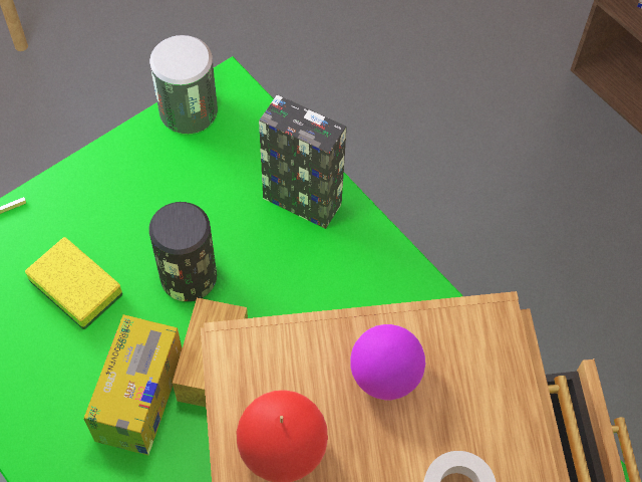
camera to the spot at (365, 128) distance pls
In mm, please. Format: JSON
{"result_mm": 2332}

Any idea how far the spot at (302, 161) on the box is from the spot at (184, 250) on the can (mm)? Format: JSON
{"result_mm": 168}

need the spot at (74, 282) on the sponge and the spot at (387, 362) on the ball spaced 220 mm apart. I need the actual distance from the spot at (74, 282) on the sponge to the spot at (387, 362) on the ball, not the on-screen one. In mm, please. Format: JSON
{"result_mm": 511}

